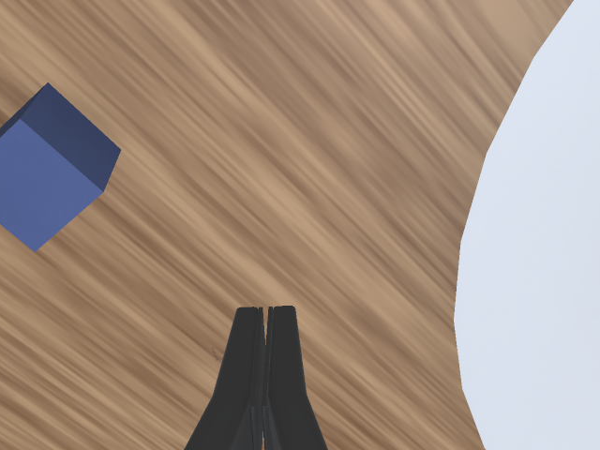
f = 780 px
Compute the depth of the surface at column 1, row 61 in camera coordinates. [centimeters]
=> 15.8cm
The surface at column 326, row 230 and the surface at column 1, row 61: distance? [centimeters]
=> 7.7cm
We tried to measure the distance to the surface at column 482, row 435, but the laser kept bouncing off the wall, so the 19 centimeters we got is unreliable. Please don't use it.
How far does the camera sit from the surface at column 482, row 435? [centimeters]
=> 18.8cm
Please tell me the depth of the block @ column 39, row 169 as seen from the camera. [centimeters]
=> 14.8cm
